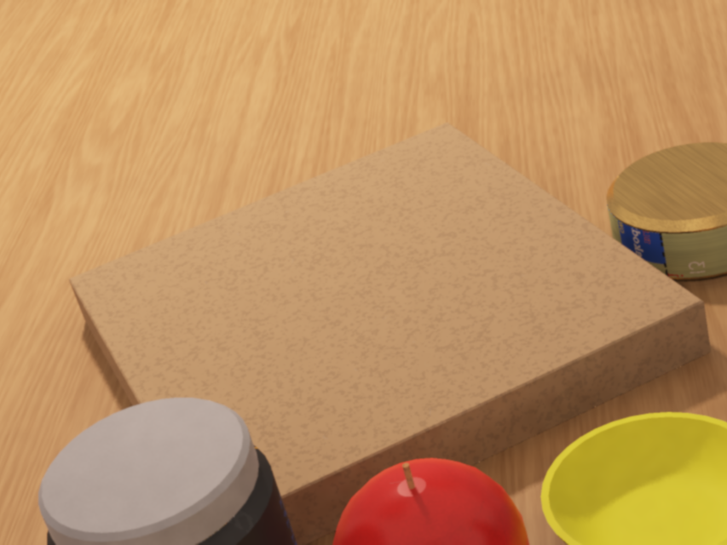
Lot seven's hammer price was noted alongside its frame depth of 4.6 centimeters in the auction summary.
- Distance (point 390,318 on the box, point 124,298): 15.9 centimeters
